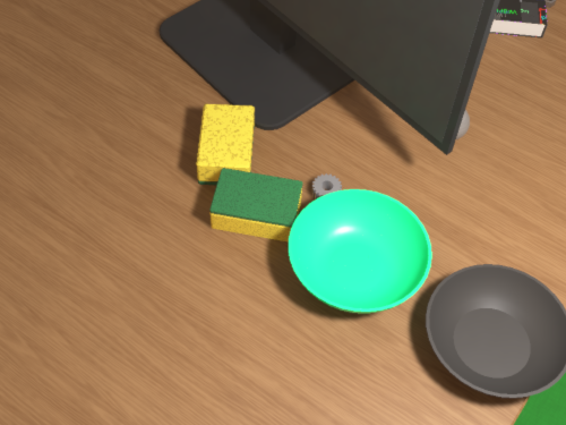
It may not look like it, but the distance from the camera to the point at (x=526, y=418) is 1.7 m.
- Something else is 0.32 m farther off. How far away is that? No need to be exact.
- 2.02 m
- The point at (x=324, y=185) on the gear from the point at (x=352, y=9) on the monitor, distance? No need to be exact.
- About 0.19 m
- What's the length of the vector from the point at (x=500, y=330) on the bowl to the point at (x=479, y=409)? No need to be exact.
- About 0.08 m
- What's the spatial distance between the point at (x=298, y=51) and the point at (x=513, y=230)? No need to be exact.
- About 0.33 m
